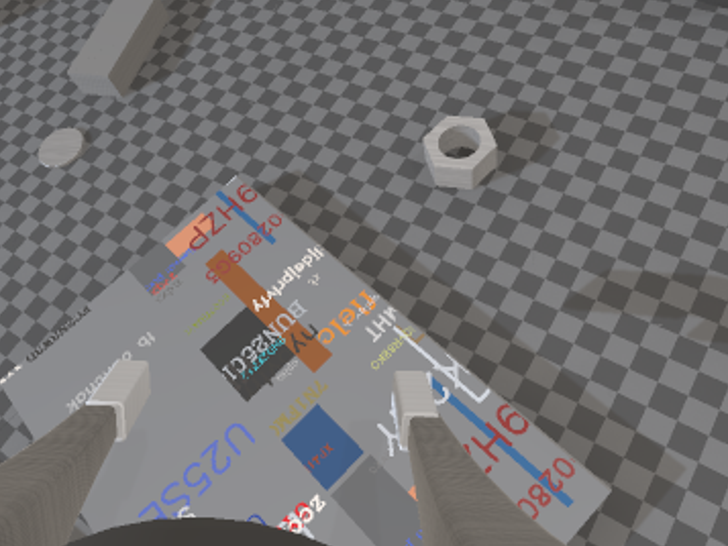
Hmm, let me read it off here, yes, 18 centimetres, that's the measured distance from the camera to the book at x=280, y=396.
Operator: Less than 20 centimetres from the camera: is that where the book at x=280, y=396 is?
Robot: yes
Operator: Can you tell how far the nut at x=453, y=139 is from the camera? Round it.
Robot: 22 centimetres
